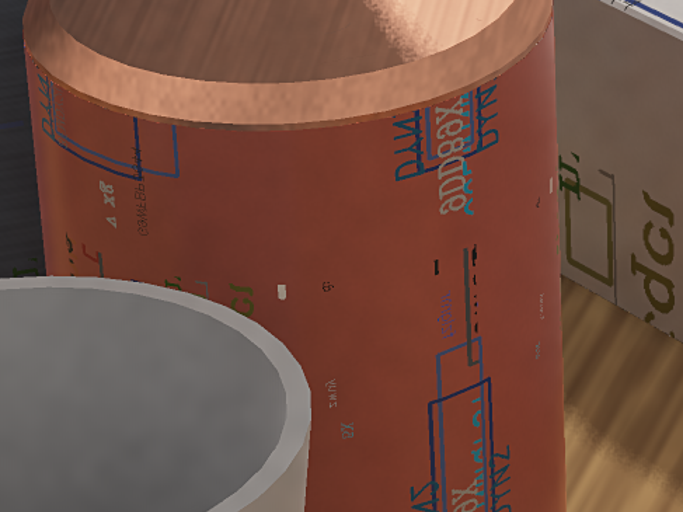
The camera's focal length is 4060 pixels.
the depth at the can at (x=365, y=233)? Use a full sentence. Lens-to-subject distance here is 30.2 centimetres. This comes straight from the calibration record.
The z-distance from the camera to the can at (x=365, y=233) is 30.2 centimetres.

